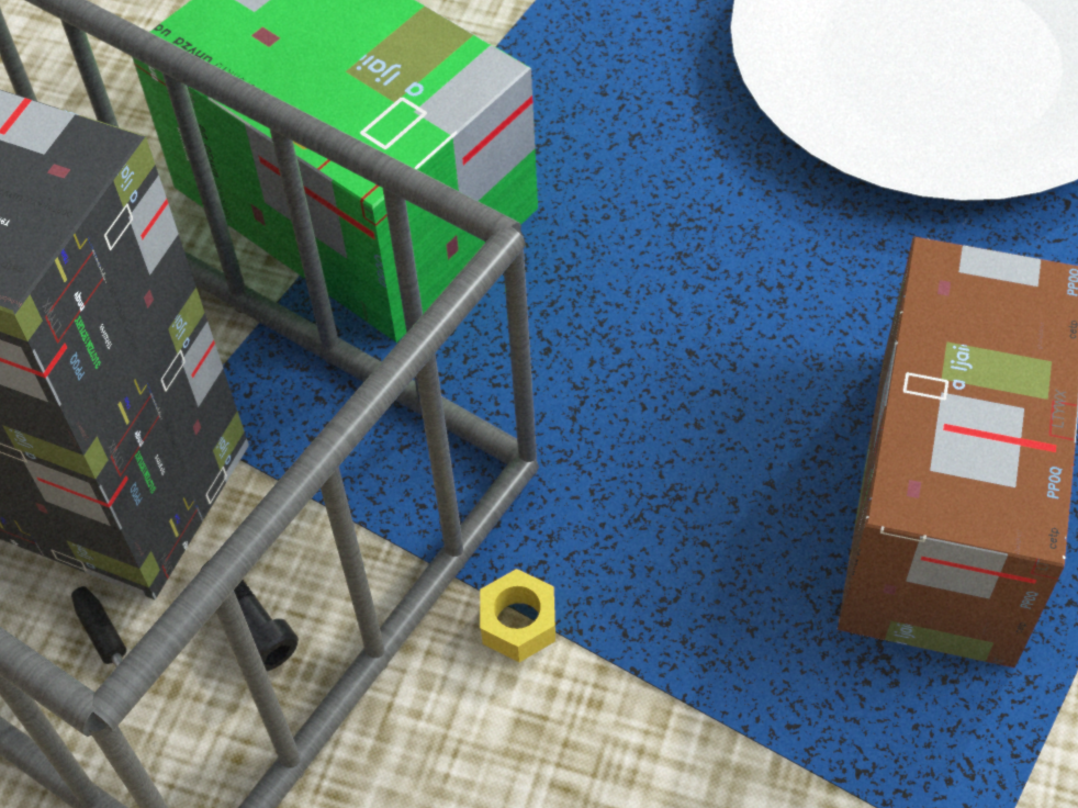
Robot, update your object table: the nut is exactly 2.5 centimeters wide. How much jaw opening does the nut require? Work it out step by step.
Actual span = 2.5 cm (given)
There's nothing to calculate: the width is 2.5 cm.
